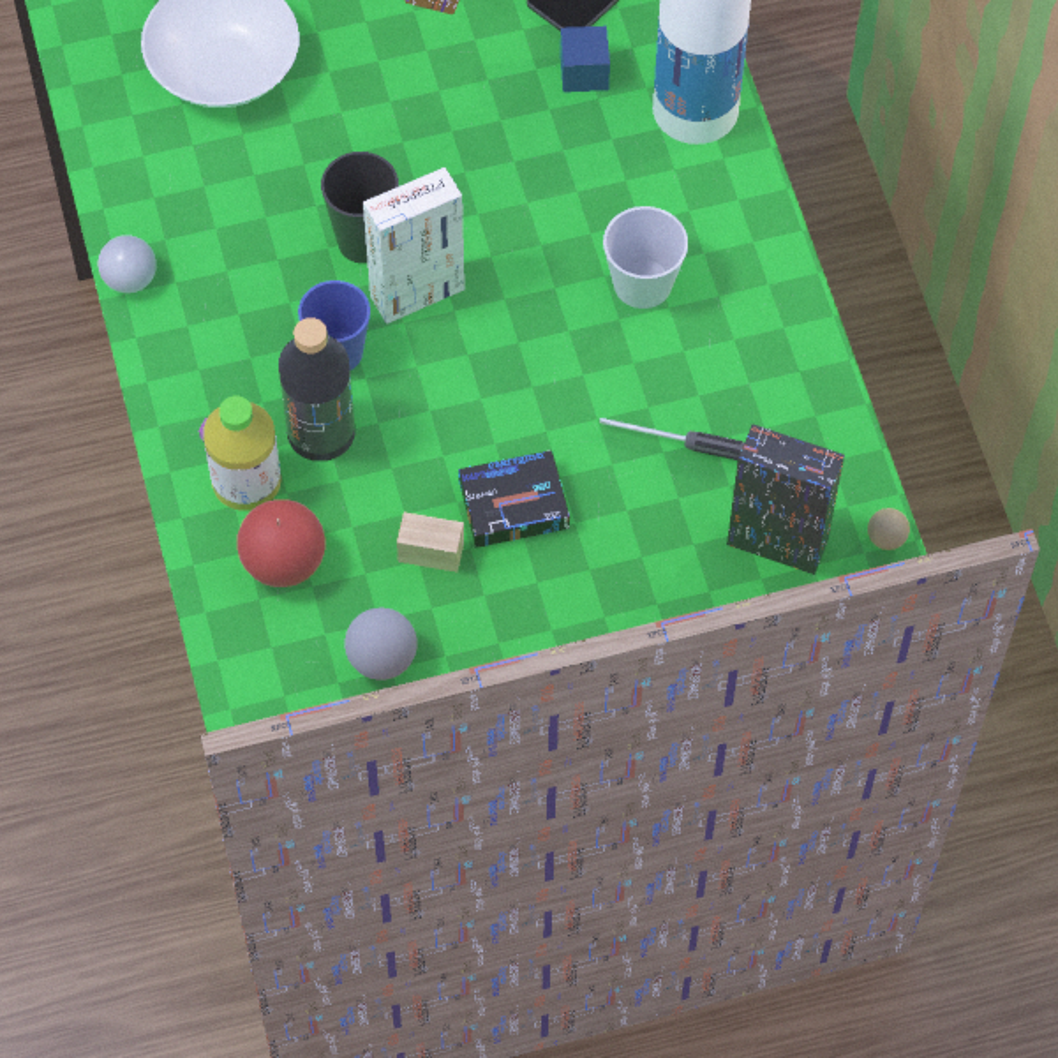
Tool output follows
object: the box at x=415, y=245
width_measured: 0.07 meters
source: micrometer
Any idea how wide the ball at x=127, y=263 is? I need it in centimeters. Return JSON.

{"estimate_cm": 4}

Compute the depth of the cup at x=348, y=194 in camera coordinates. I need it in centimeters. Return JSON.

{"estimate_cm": 231}

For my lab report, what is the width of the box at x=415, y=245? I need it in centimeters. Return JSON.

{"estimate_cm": 7}

